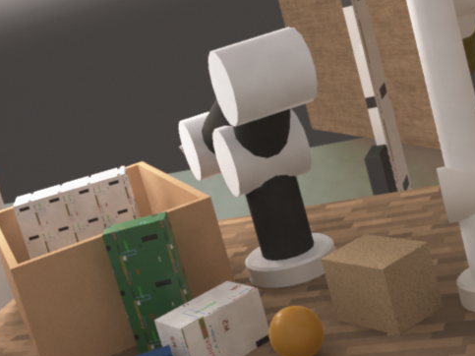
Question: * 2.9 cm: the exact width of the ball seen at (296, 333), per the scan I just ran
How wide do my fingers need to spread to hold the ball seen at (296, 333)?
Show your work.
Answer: Actual span = 2.9 cm (as stated)
No estimate is needed, so the answer is 2.9 cm.
